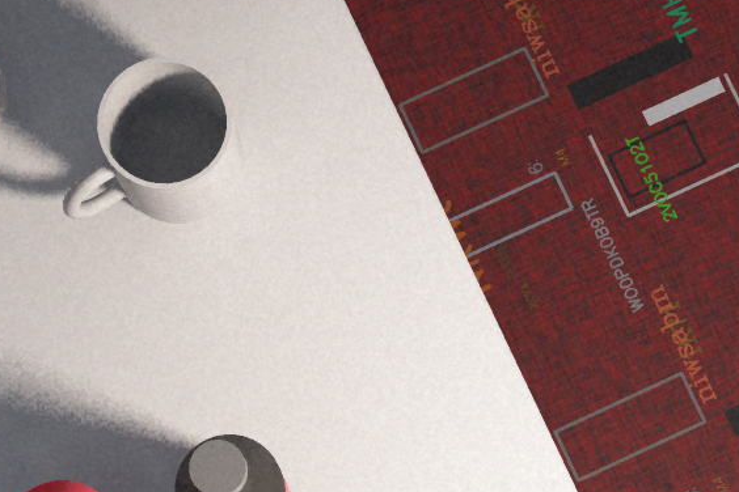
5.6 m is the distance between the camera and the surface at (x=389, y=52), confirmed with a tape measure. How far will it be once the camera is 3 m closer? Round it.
2.6 m.
